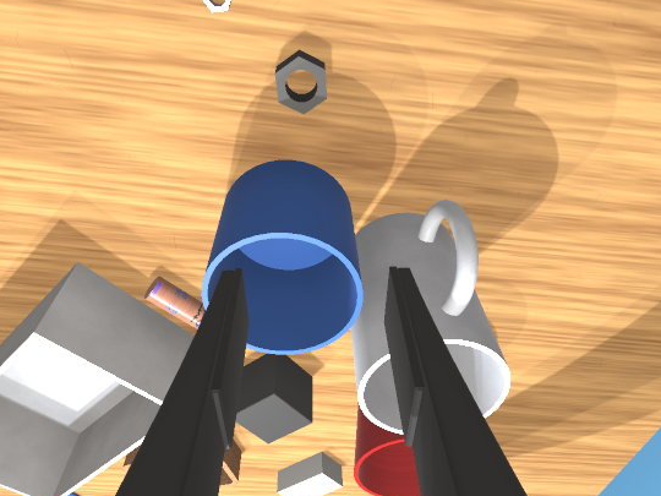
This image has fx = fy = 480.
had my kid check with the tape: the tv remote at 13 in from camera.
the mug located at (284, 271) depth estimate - 13 in
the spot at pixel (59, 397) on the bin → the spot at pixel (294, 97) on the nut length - 13.1 in
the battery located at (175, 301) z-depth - 13 in
